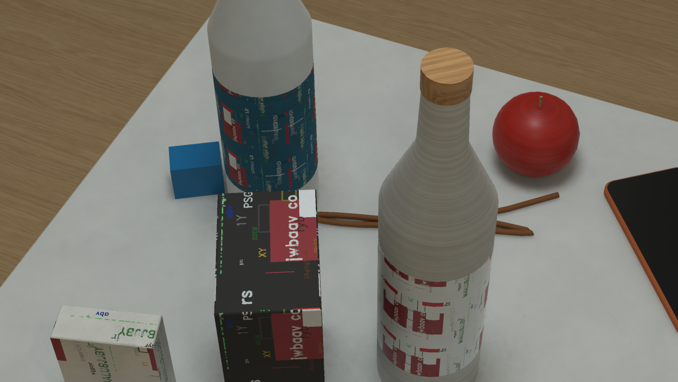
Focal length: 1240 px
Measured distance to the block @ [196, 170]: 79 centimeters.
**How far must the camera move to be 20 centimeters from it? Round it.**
59 centimeters.

